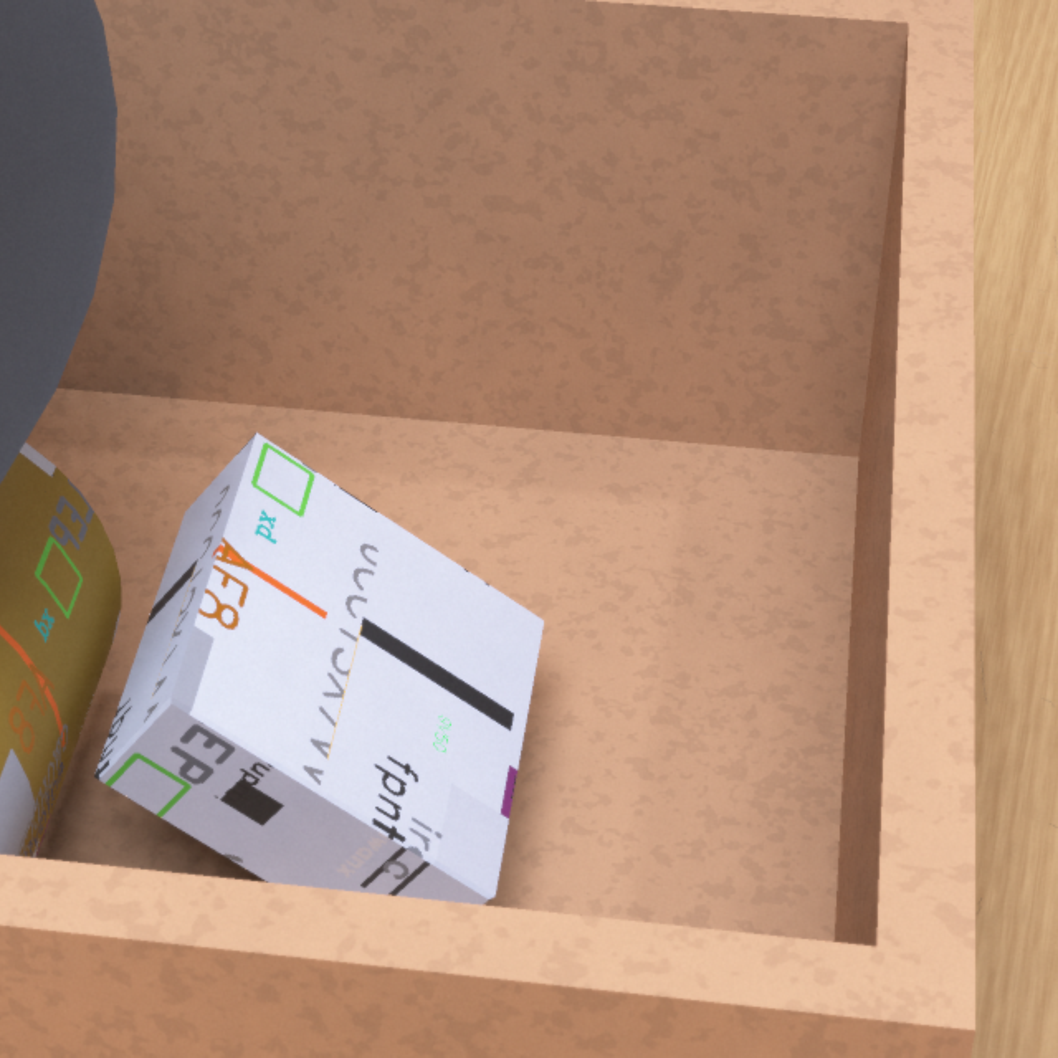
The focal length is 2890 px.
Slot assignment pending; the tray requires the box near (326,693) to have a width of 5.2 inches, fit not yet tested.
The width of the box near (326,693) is 3.2 inches.
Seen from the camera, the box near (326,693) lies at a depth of 21.8 inches.
